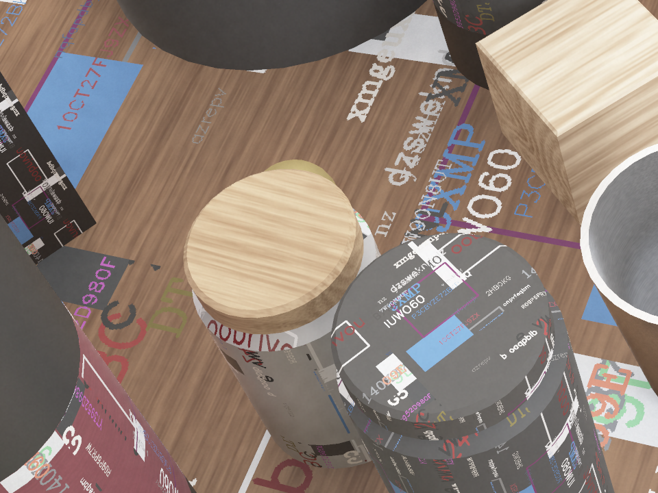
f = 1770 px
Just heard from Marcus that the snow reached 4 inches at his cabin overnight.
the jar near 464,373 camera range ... 21 inches
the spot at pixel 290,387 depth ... 25 inches
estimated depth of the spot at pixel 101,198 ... 32 inches
